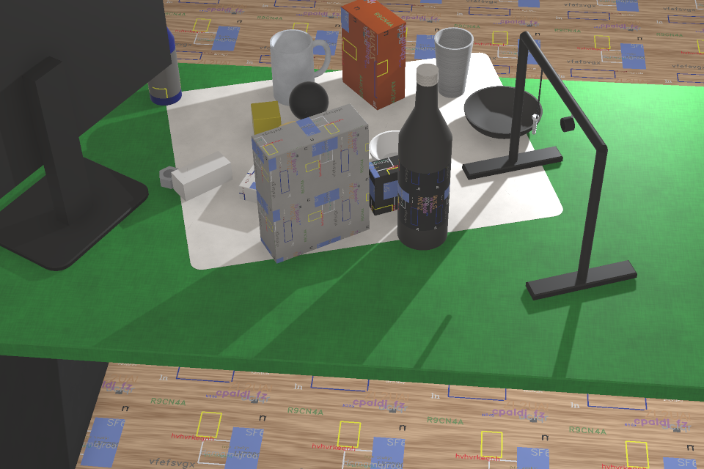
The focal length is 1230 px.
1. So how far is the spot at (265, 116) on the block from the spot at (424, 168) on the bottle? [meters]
0.38
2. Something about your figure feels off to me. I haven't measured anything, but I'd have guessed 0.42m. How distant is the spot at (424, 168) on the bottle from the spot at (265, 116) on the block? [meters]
0.38
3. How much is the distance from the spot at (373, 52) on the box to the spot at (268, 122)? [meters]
0.21
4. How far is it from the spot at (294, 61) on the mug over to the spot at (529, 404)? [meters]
0.96
